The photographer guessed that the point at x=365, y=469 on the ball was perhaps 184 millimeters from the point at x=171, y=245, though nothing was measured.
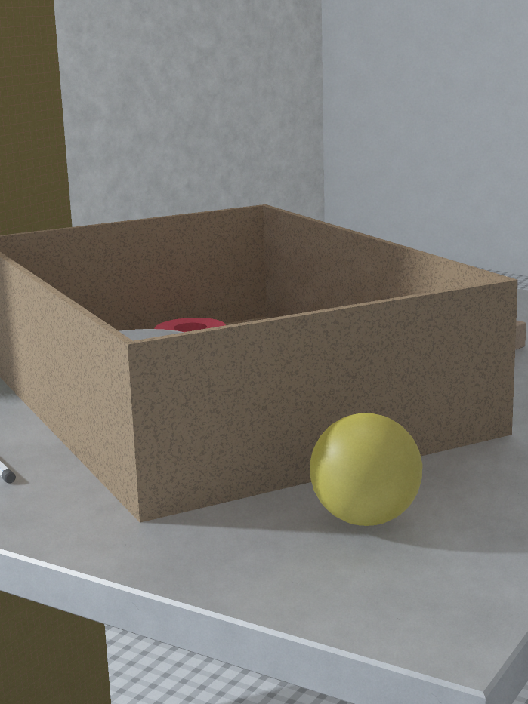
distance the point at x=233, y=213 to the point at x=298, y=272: 95 millimeters.
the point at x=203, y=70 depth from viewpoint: 5072 millimeters.
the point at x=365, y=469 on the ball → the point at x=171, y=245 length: 501 millimeters.
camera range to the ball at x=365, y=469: 682 millimeters.
